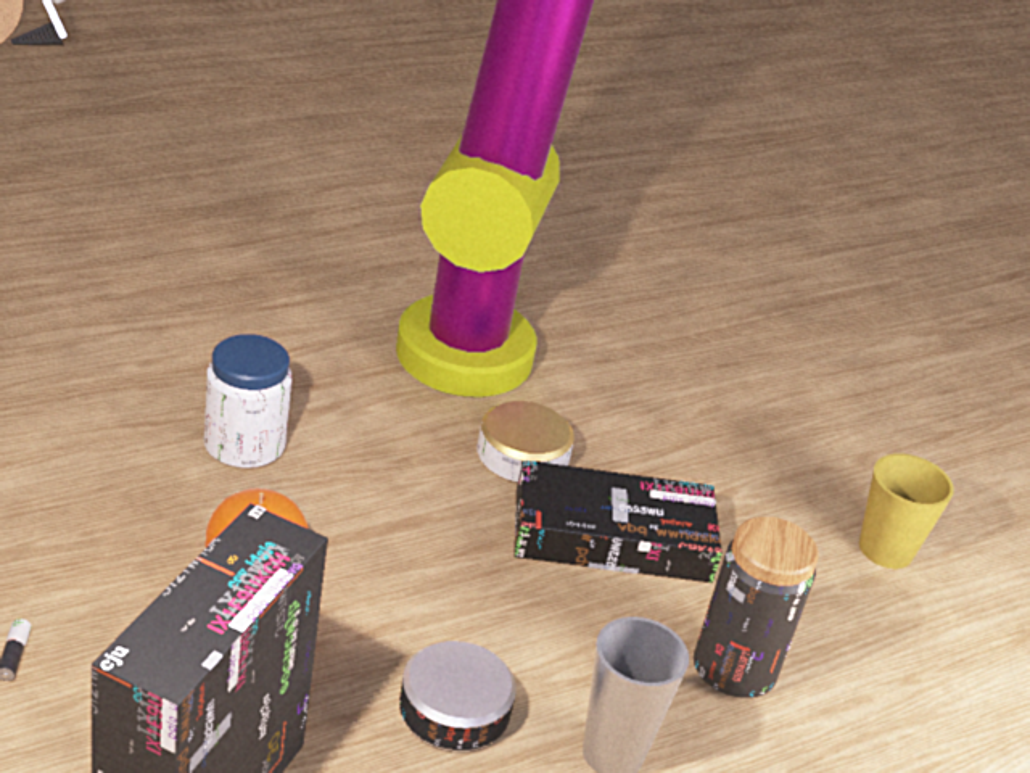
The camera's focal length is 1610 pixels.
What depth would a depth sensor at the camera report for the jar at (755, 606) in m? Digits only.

1.21

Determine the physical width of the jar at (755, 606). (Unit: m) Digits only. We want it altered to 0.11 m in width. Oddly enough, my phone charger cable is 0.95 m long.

0.07

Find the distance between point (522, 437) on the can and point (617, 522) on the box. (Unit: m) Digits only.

0.13

